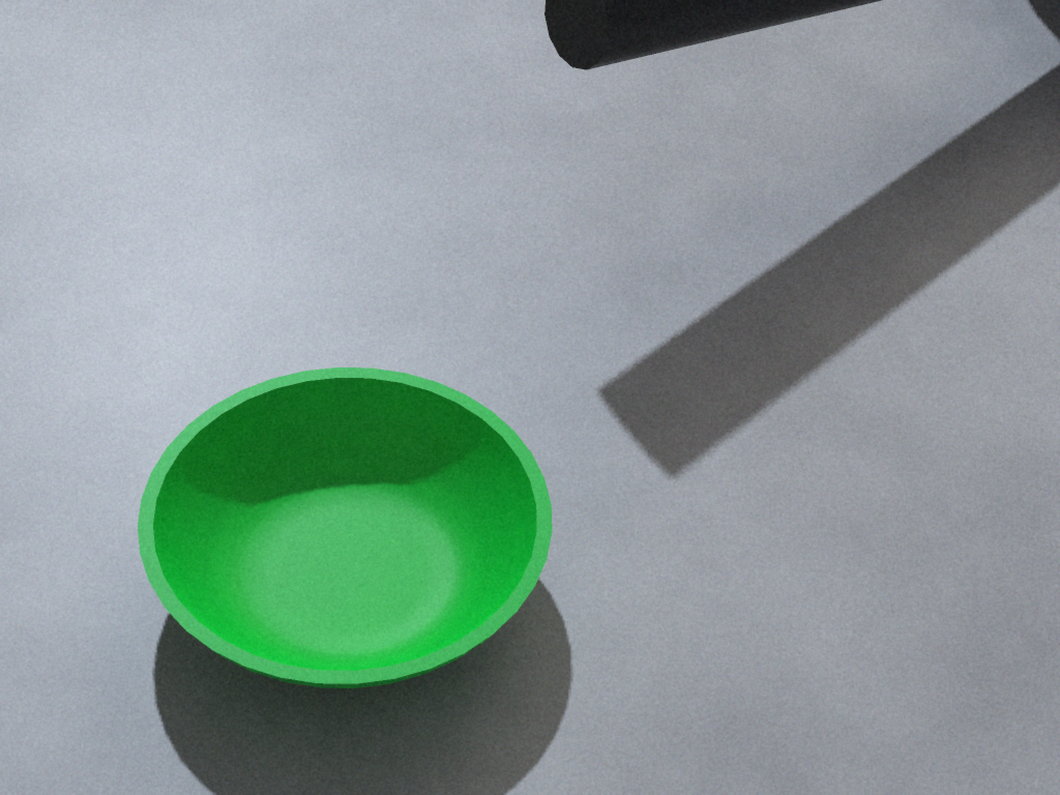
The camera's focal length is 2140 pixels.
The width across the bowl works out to 8cm.
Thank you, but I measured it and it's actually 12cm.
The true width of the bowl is 12cm.
